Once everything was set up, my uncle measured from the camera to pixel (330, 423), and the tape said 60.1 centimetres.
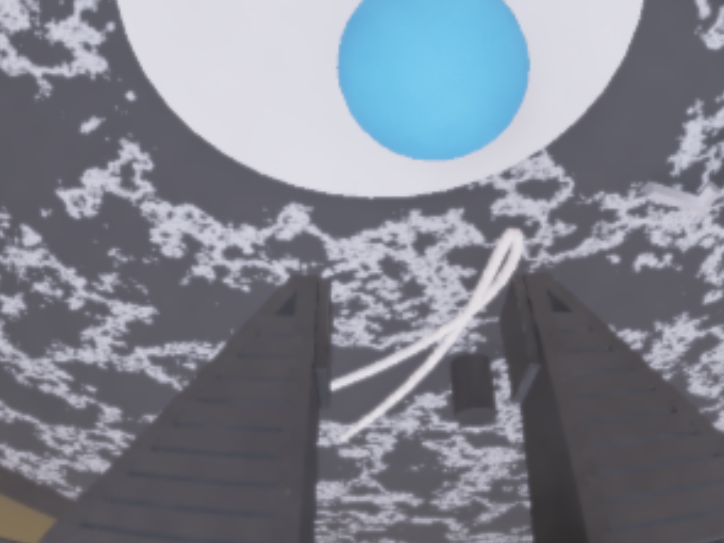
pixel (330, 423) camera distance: 60.1 centimetres
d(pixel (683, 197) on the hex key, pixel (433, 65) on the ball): 23.4 centimetres
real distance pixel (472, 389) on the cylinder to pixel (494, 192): 18.9 centimetres
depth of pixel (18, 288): 43.1 centimetres
